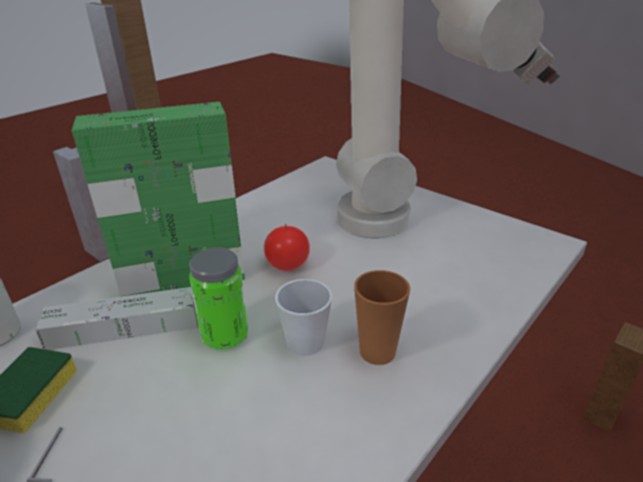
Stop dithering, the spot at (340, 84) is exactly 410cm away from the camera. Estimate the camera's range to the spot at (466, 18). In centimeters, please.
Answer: 56cm
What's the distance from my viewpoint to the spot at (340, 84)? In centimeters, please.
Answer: 410cm
